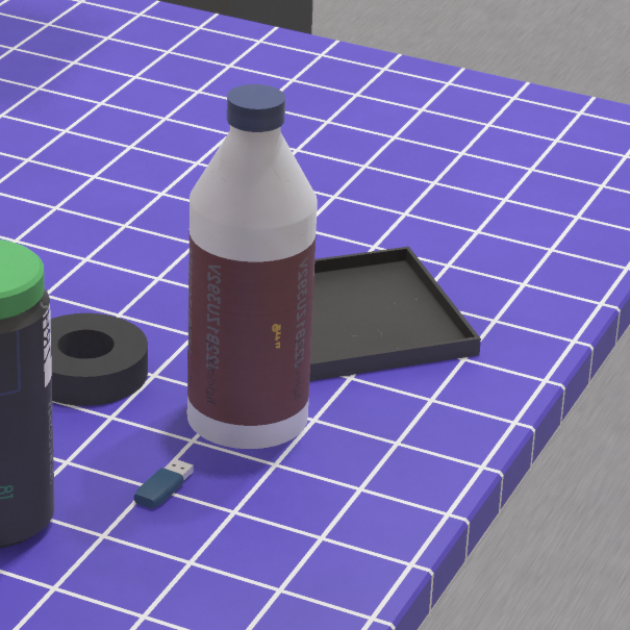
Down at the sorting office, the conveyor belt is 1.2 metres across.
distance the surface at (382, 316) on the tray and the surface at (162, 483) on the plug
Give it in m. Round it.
Roughly 0.2 metres
